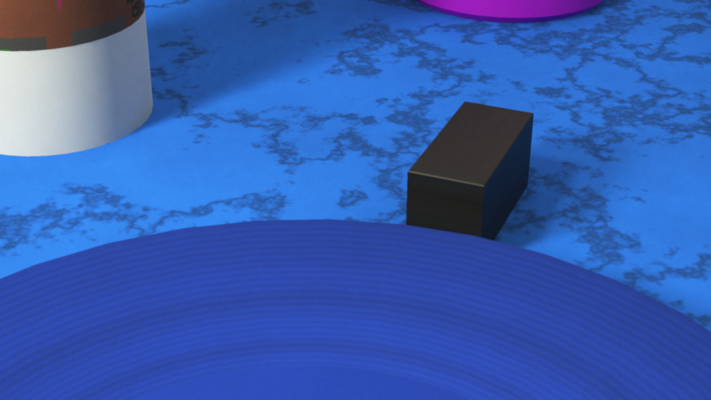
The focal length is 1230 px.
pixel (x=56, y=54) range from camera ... 42.1 centimeters
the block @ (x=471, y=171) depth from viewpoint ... 36.9 centimeters
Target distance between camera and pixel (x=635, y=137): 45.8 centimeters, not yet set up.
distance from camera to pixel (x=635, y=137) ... 45.2 centimeters
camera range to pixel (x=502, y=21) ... 55.3 centimeters
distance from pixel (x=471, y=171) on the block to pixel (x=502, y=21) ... 19.9 centimeters
